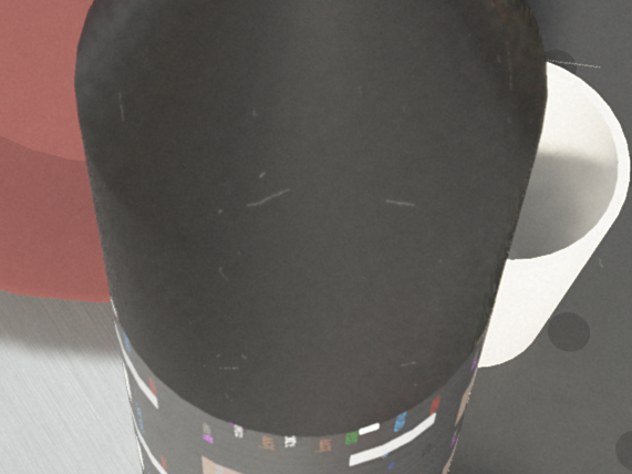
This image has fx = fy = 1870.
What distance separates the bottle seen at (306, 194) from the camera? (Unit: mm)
About 316 mm.
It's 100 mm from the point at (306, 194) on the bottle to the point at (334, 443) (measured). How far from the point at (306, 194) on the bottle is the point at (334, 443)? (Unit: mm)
I get 100 mm.
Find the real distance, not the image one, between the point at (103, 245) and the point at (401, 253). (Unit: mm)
It comes to 78 mm.
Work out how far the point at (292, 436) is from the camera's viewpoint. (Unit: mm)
392 mm from the camera.
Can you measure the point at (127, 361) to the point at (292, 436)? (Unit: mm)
Straight line: 48 mm.
